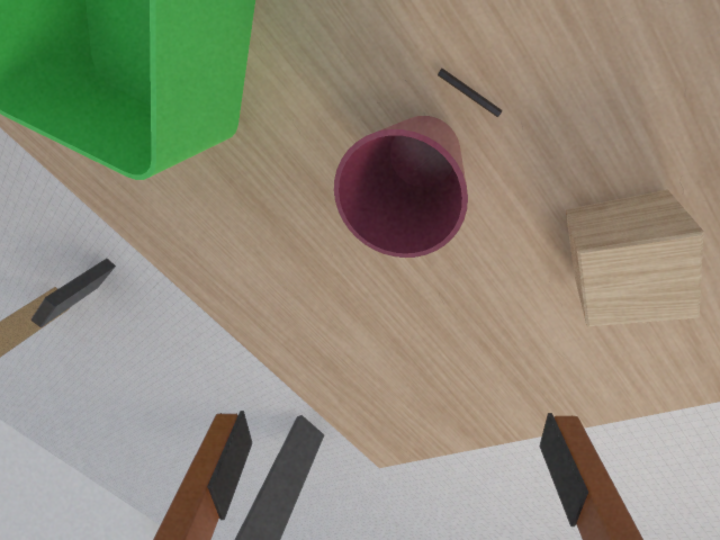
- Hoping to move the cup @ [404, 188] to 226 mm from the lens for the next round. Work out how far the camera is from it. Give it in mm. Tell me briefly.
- Maybe 277 mm.
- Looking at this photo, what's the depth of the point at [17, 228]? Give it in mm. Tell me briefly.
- 1735 mm, roughly.
